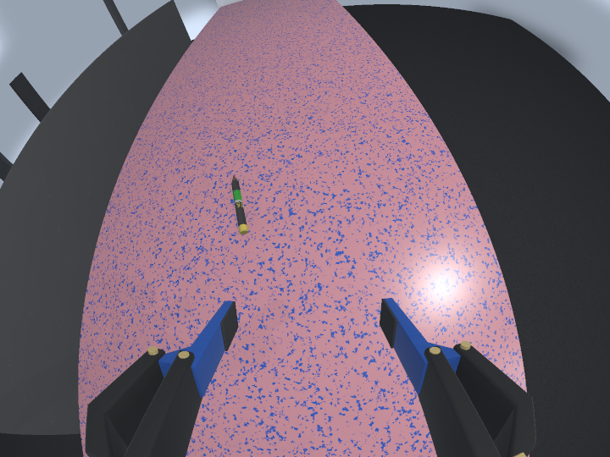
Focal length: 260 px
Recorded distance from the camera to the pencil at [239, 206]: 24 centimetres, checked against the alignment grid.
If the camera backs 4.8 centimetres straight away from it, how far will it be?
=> 28.8 centimetres
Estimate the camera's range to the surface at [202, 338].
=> 8.2 centimetres
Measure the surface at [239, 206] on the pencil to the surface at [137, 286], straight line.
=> 13.4 centimetres
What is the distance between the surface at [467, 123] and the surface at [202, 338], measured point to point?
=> 159.3 centimetres
